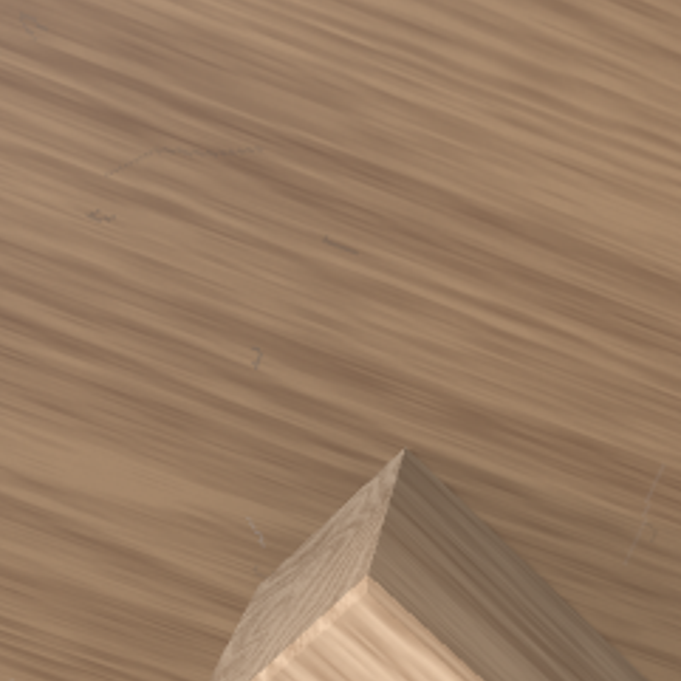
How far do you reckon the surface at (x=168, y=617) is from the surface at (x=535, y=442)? 6 cm
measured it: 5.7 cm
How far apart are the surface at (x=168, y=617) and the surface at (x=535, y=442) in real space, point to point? 5.7 cm
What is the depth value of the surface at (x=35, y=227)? 13.4 cm
